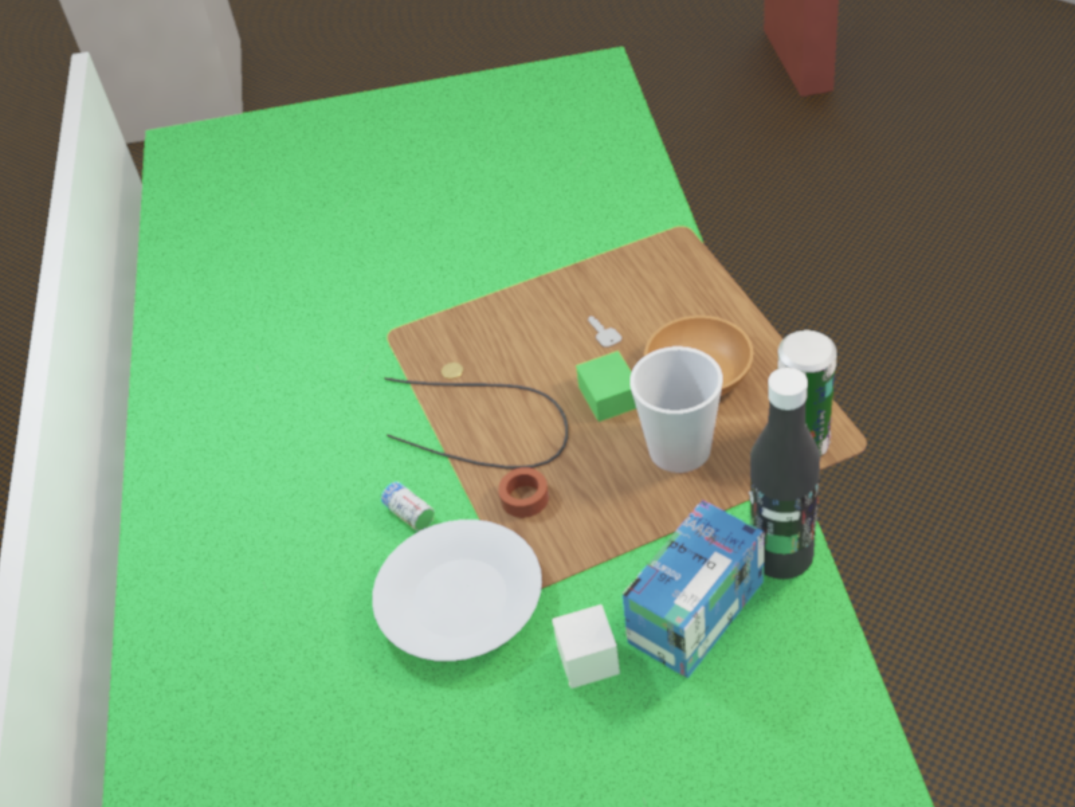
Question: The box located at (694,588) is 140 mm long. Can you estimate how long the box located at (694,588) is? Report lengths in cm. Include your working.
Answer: Real span = 14.0 cm (given)
So the length is 14.0 cm.
